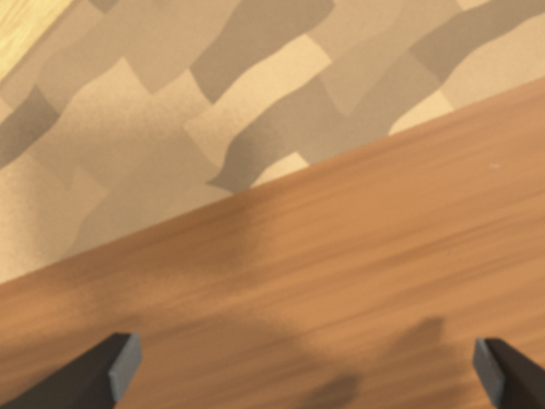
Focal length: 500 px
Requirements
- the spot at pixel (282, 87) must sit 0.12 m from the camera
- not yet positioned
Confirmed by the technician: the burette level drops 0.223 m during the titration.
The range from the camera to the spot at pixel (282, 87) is 0.11 m.
